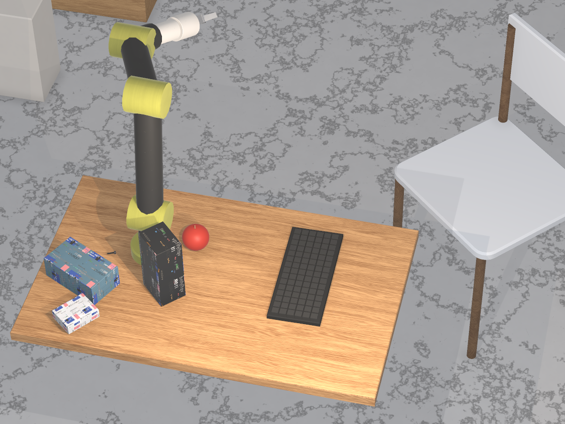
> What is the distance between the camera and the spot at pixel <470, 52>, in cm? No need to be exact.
606 cm
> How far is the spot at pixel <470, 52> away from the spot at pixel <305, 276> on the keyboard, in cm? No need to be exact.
209 cm
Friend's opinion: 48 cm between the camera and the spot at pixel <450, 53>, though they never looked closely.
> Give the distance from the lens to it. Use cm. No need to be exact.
606 cm
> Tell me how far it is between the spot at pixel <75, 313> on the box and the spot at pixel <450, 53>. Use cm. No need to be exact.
237 cm
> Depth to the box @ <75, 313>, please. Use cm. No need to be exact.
411 cm
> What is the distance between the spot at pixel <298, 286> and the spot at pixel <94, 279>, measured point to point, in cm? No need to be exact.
49 cm
